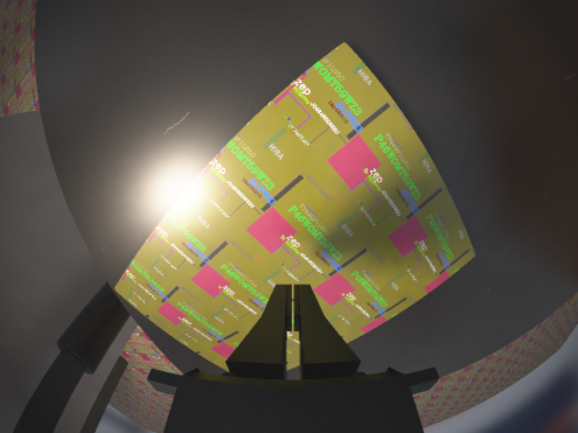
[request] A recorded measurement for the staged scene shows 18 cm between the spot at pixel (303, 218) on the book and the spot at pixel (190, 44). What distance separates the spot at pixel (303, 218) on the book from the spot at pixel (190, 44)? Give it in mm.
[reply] 180
